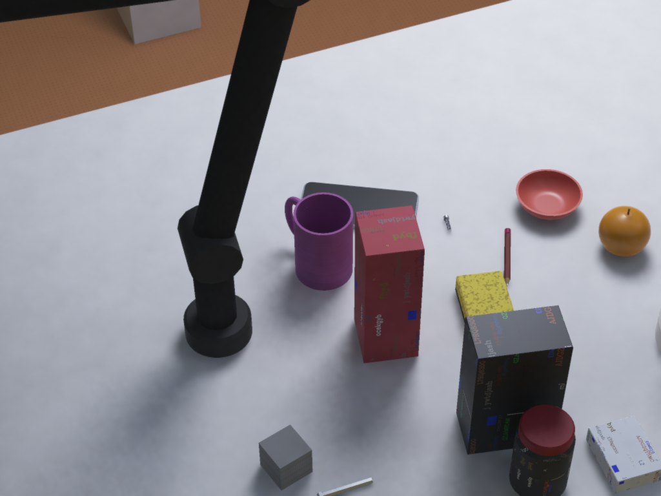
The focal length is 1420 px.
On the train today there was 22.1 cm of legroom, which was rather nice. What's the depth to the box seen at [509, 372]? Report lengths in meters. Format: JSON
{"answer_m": 1.51}
